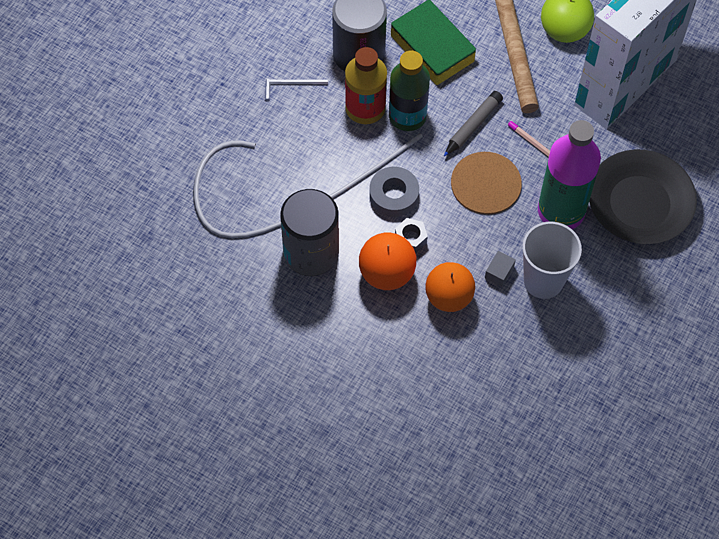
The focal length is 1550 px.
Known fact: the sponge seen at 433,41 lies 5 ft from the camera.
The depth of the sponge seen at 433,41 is 5 ft.
